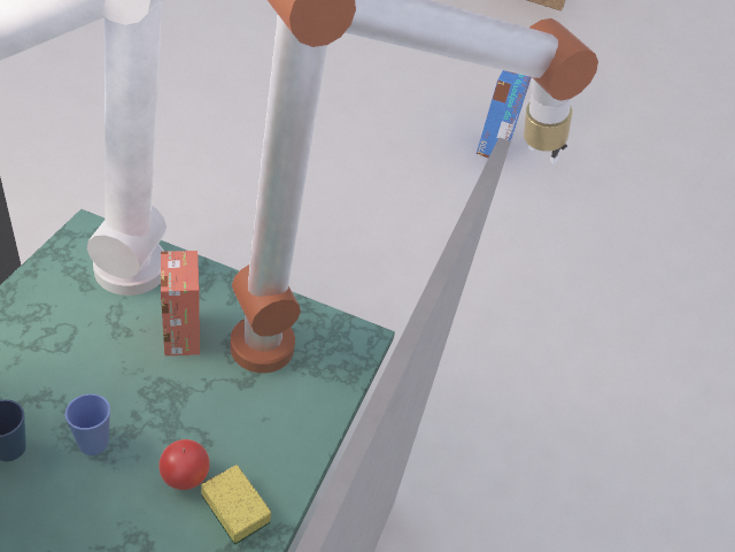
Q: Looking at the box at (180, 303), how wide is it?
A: About 6 cm
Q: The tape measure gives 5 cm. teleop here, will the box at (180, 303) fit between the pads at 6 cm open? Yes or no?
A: Yes
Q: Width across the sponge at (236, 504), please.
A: About 6 cm
